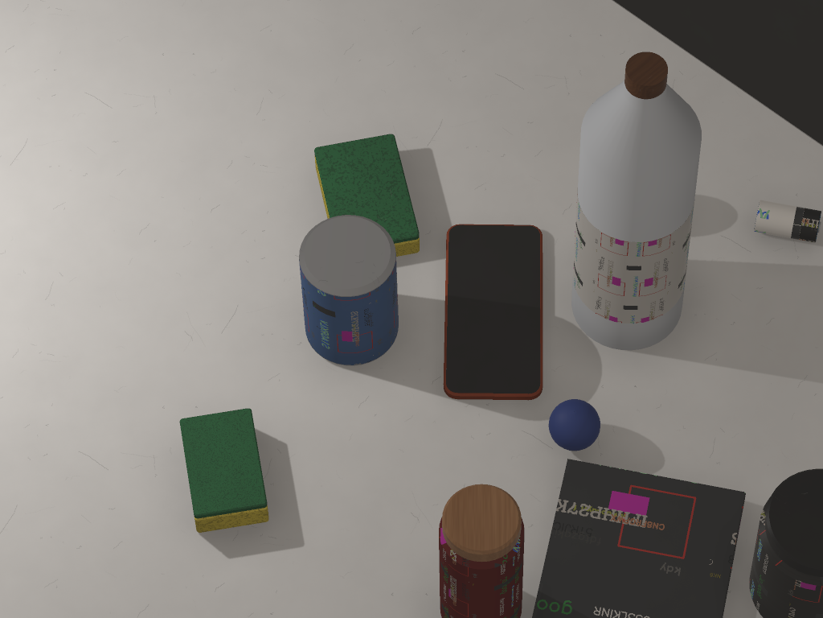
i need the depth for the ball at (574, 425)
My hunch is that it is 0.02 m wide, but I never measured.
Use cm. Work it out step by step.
Actual size ≈ 3.9 cm
Edges: (549, 425), (599, 425)
Size in pixels = 599 - 549 = 50 px
Focal length ≈ 2980 px
Distance = focal length × actual size / size in pixels = 2980 × 3.9 / 50 = 232.4 cm
